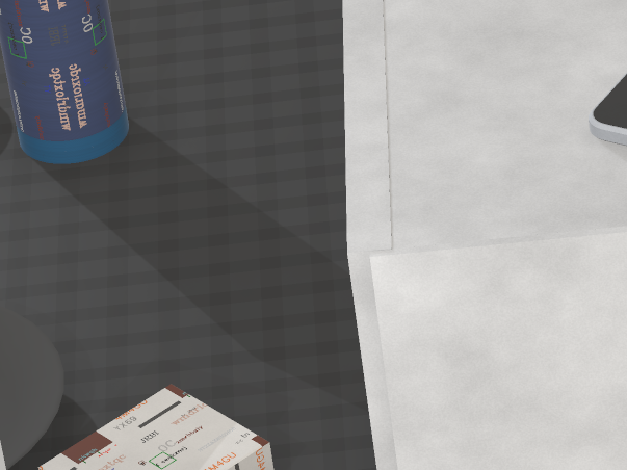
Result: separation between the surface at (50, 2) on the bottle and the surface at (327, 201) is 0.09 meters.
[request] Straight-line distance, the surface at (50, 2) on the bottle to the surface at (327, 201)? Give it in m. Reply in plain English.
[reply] Straight line: 0.09 meters.
